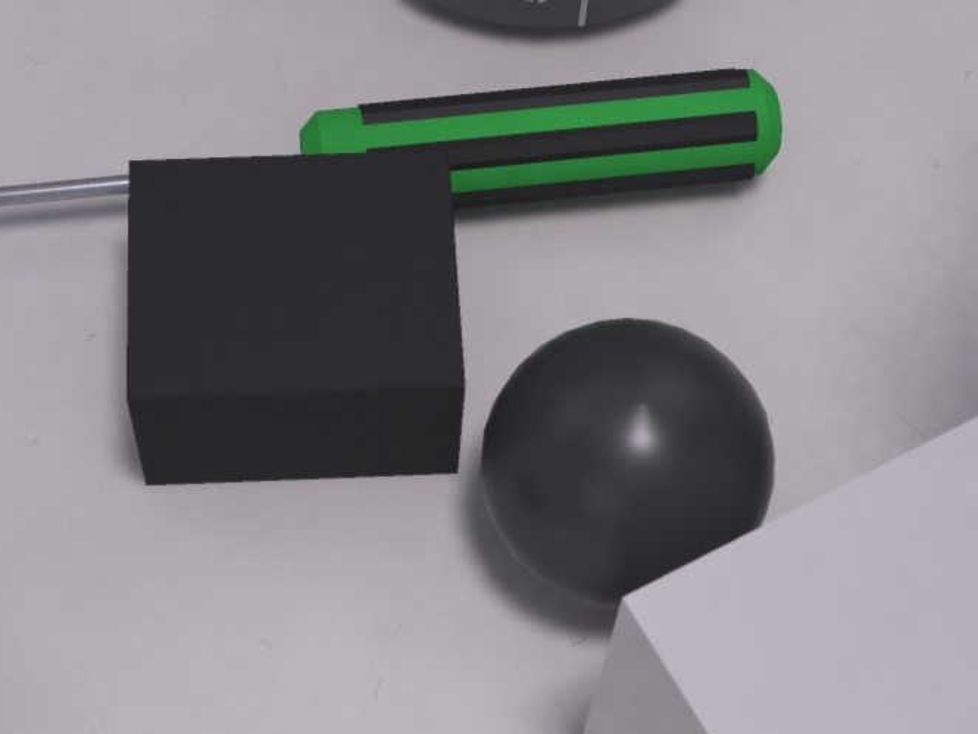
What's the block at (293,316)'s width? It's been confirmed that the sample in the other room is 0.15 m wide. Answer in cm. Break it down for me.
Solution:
Depth ~ 30.6 cm
Edges: (127, 323), (459, 311)
Size in pixels = sqrt((459 - 127)**2 + (323 - 311)**2) = 332 px
Focal length ~ 2090 px
Physical size = depth * size in pixels / focal length = 30.6 * 332 / 2090 = 4.9 cm
